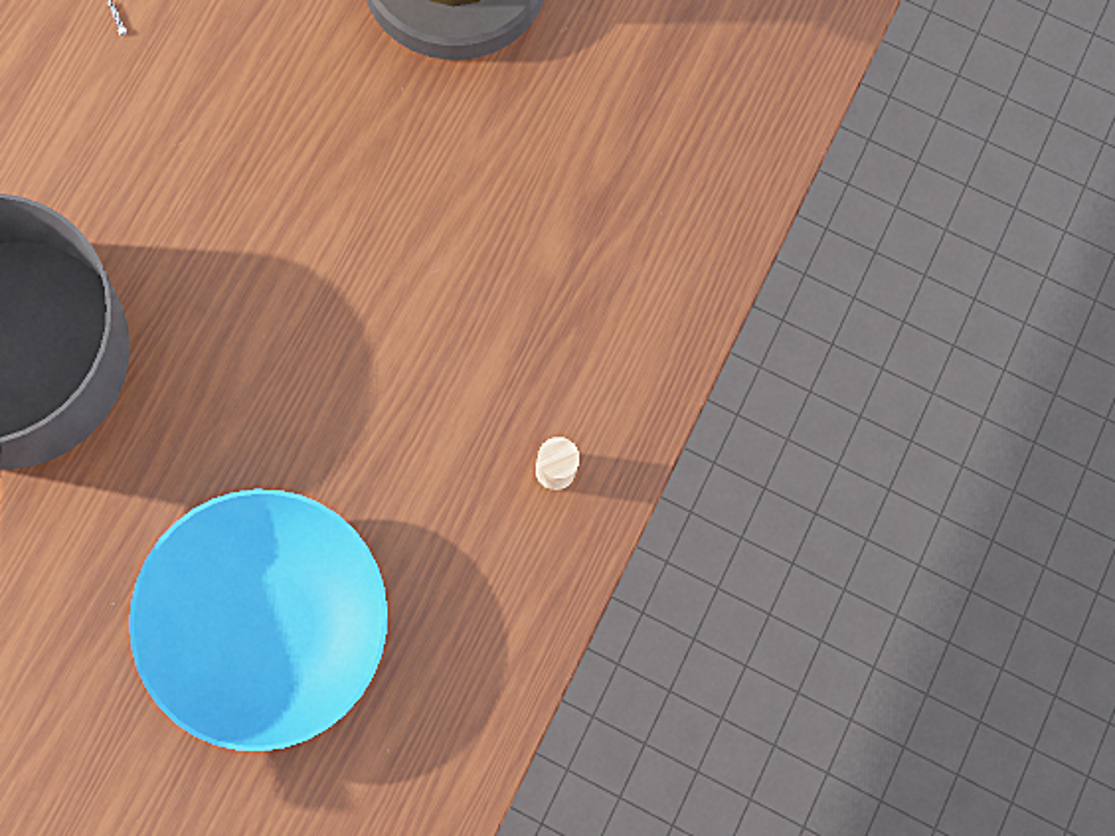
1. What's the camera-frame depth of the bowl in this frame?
1.31m
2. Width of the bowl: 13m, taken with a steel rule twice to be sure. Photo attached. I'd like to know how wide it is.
13m can't be right. It looks like about 0.17m.
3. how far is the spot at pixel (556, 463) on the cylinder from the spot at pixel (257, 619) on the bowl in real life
0.22m
